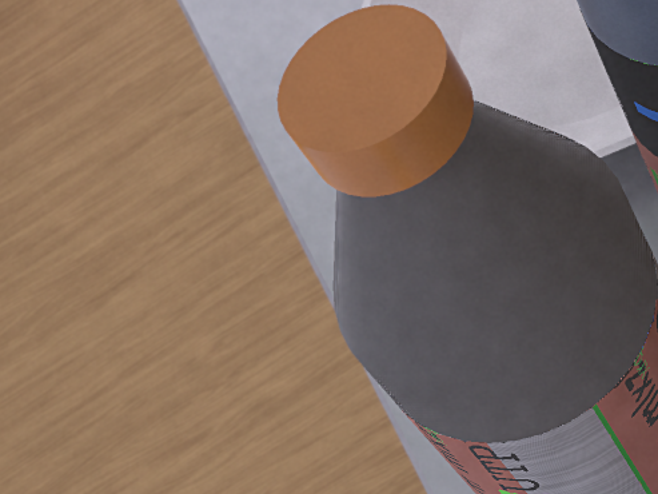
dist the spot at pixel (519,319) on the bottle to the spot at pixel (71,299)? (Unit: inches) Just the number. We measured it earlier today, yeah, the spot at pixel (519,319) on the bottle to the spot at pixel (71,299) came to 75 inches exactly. 75
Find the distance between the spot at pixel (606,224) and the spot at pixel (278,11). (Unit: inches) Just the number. 13.8
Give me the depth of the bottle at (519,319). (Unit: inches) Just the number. 10.8
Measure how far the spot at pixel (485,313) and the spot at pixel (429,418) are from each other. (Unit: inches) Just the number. 1.5
